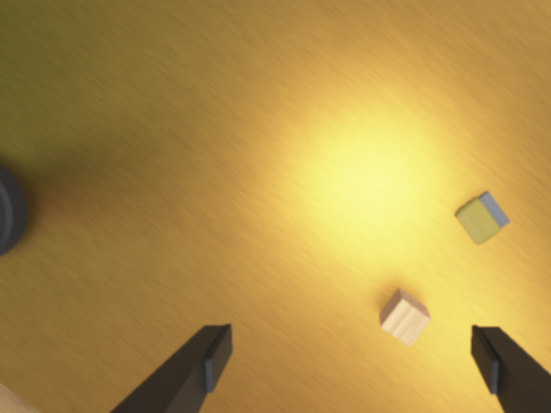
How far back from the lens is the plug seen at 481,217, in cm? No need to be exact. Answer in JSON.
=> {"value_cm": 36}
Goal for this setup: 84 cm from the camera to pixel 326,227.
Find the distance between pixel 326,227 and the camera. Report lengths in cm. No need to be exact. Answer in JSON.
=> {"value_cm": 39}
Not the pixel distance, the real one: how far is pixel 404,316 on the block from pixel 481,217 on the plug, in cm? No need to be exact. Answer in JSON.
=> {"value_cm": 10}
